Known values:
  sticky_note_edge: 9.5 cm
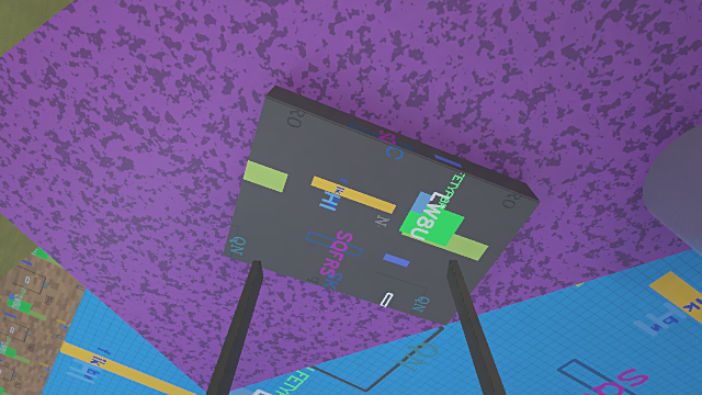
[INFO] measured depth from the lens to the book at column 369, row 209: 23.9 cm.
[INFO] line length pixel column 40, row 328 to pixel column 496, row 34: 189.3 cm.
